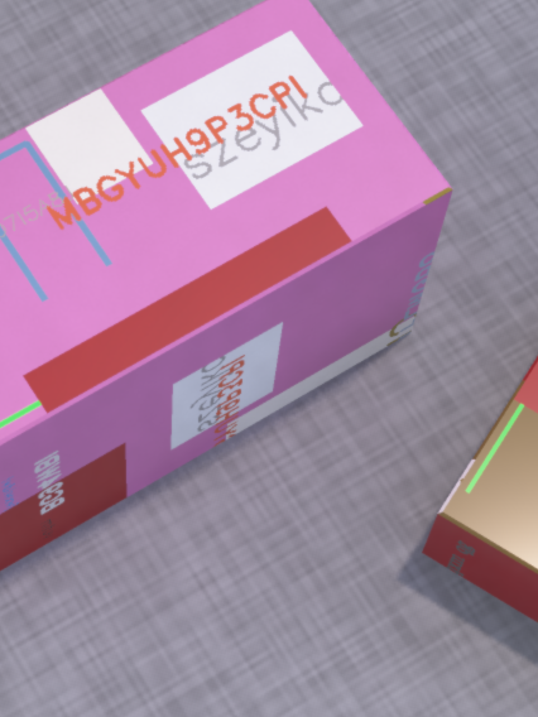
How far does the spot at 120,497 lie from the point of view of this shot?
509mm
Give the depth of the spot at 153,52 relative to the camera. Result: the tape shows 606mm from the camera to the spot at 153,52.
606mm
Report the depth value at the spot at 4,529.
511mm
